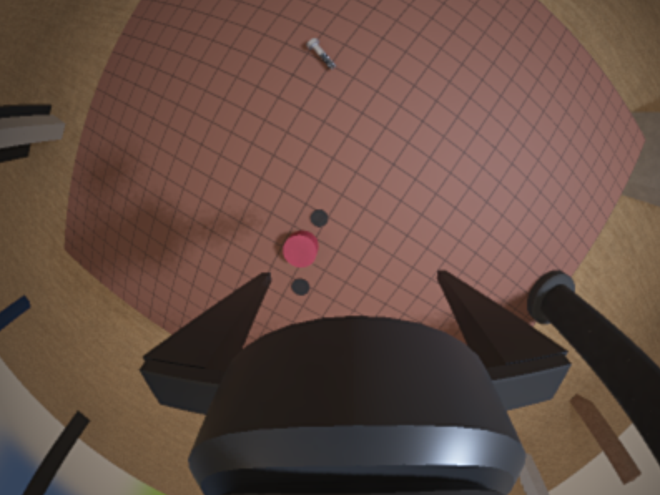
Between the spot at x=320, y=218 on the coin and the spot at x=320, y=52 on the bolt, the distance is 19 cm.
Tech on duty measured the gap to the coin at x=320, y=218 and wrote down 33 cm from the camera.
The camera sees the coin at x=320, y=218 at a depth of 33 cm.
